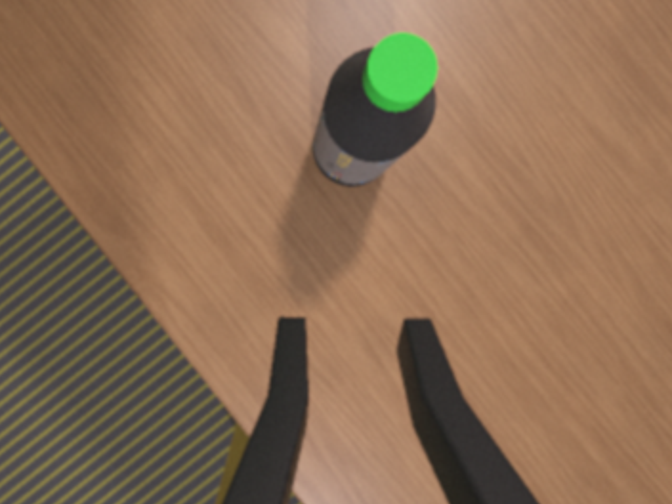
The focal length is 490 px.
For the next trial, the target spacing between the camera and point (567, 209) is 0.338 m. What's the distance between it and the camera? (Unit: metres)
0.383 m.
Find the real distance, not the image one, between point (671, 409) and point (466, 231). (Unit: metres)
0.199 m.
